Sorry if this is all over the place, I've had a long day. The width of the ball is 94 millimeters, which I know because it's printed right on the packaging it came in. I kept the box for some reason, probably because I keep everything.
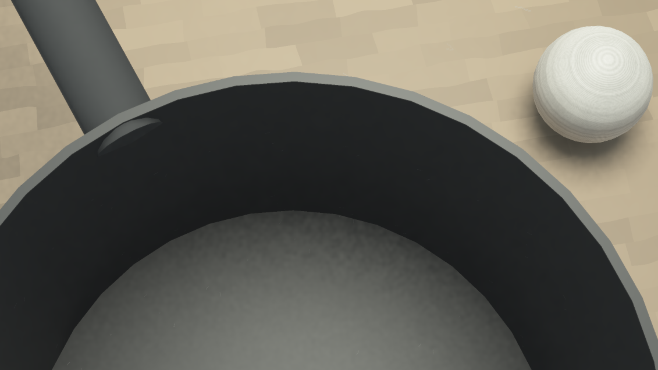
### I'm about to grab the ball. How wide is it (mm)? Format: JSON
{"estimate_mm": 94}

